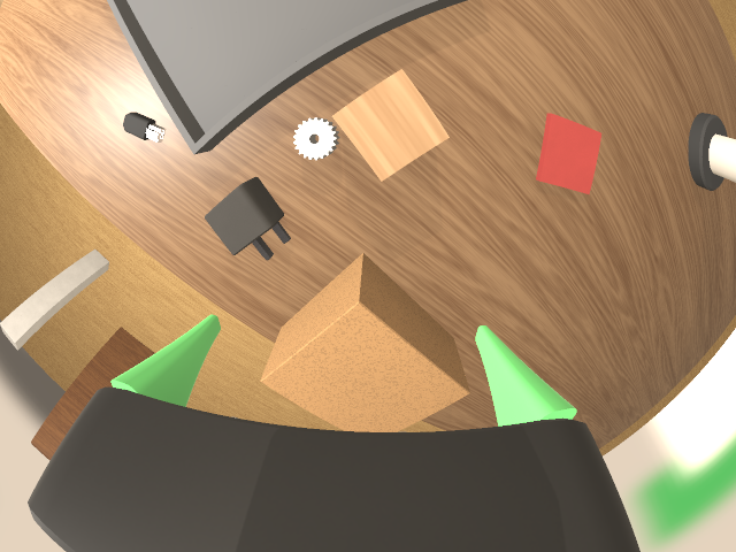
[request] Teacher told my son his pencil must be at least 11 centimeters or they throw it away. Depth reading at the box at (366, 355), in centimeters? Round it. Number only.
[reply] 19
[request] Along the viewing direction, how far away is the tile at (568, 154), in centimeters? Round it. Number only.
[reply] 18
